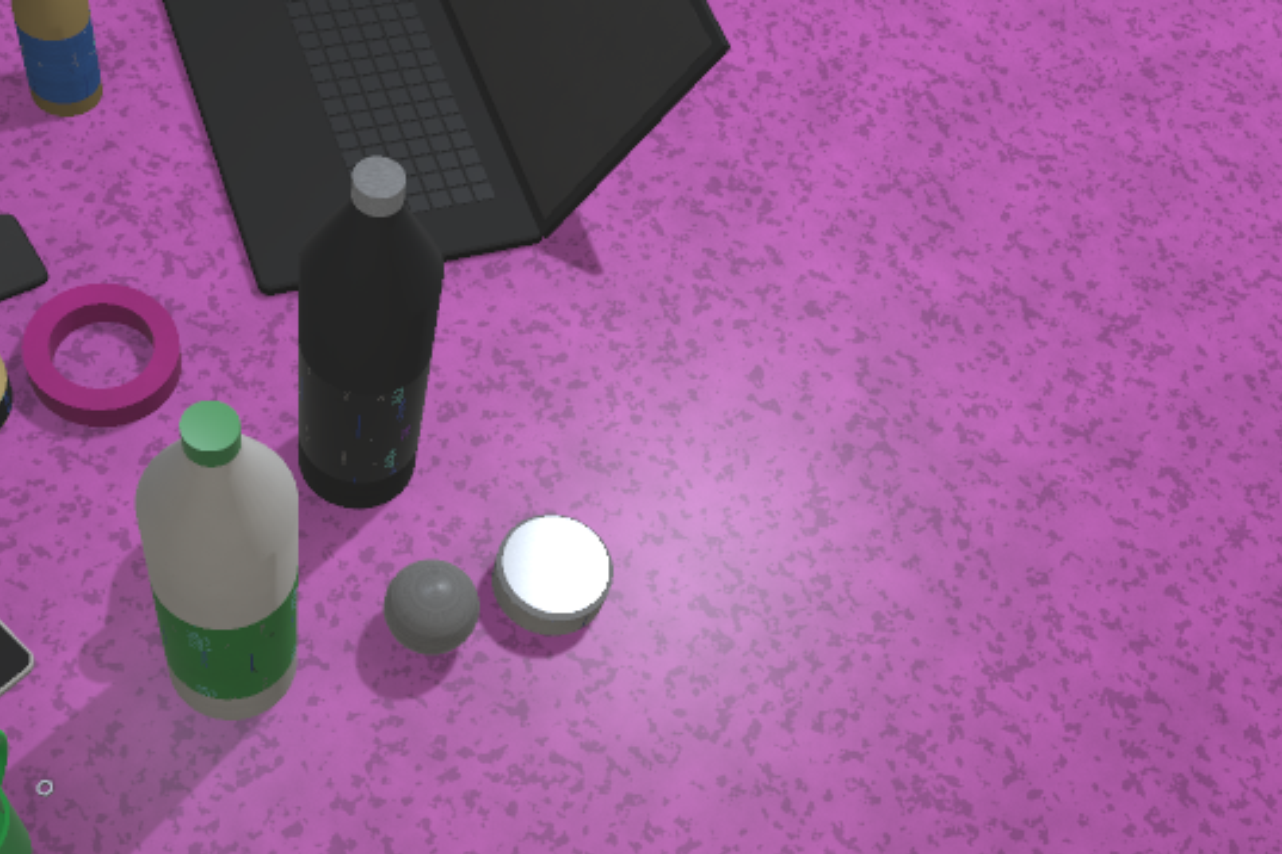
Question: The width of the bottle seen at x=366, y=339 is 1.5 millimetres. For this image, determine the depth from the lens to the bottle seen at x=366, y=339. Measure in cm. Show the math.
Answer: 1.5 millimetres can't be right, so I'll go by the picture.
Actual size ~ 8.4 cm
Edge pixels: (299, 332), (433, 332)
Size in pixels = 433 - 299 = 134 px
Focal length ~ 1430 px
Depth = focal length * actual size / size in pixels = 1430 * 8.4 / 134 = 89.6 cm
